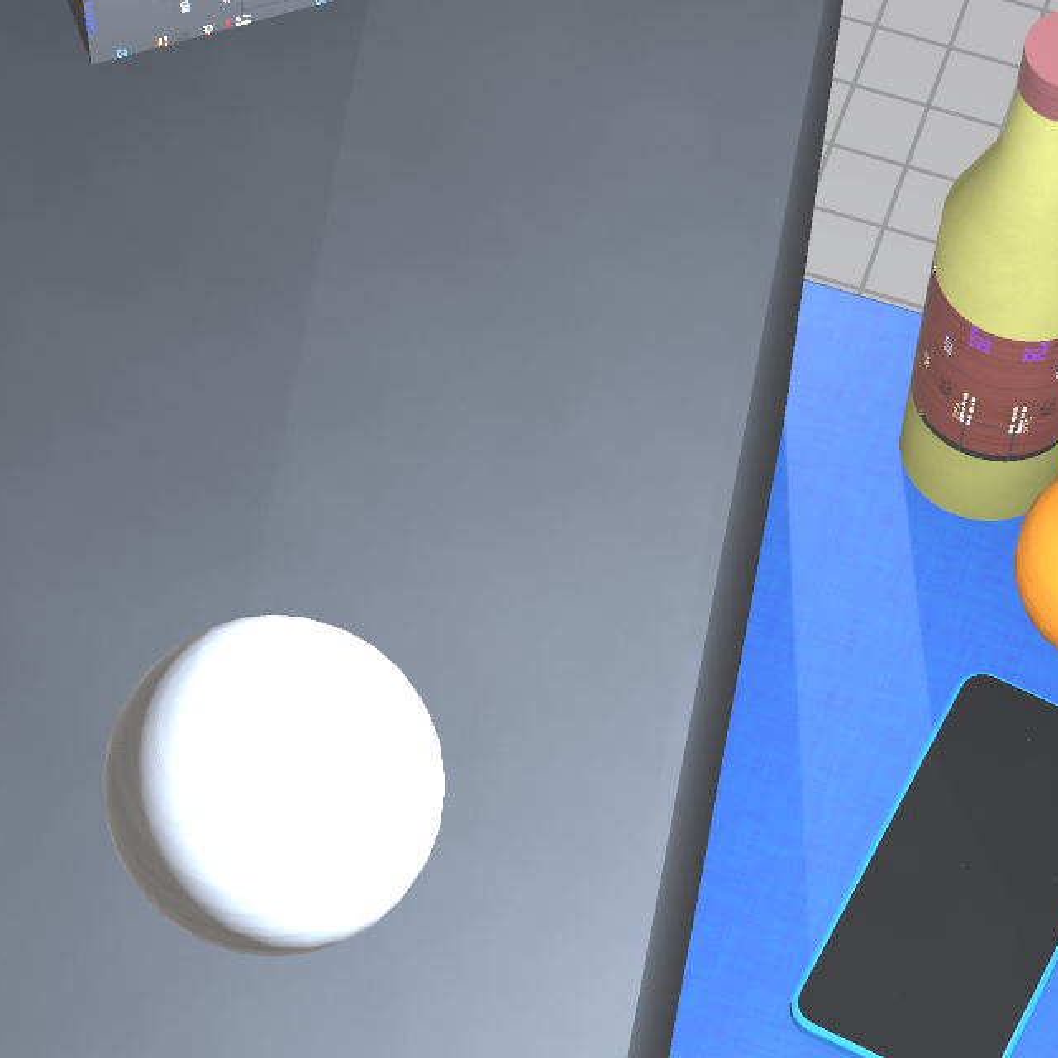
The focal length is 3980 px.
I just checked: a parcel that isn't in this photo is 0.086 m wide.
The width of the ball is 0.07 m.
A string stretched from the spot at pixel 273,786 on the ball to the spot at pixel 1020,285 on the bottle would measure 0.53 m.
